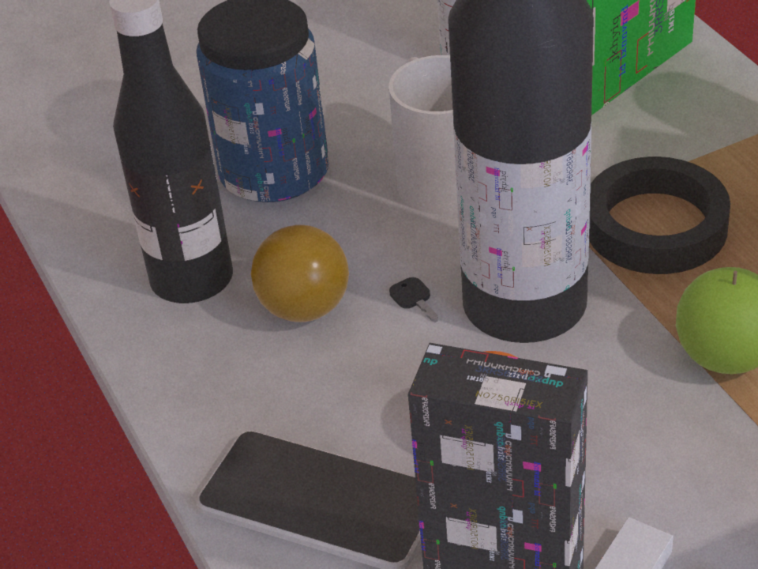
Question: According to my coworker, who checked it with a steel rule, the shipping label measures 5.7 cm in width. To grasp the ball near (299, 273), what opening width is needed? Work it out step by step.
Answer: Distance from the camera: about 106.7 cm
Opposite edges: (265, 239), (334, 307)
Span in the image = sqrt((334 - 265)^2 + (307 - 239)^2) = 97 px
Focal length: about 1580 px
Real span = distance from the camera * span in the image / focal length = 106.7 * 97 / 1580 = 6.6 cm
